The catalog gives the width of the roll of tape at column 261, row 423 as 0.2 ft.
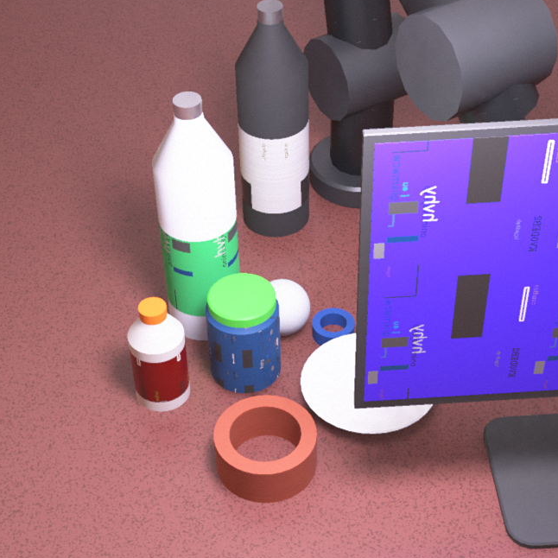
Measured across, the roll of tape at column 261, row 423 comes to 0.2 ft.
